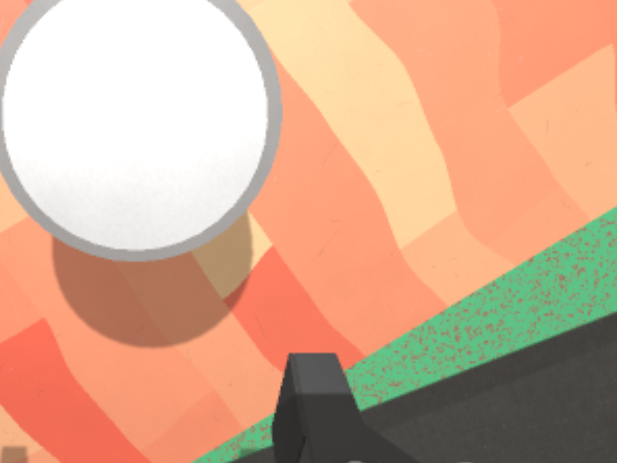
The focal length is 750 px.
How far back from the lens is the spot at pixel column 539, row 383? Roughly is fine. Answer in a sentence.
Seen from the camera, the spot at pixel column 539, row 383 lies at a depth of 118 cm.
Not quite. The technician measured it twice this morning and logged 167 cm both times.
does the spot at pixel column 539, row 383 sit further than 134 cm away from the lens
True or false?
true
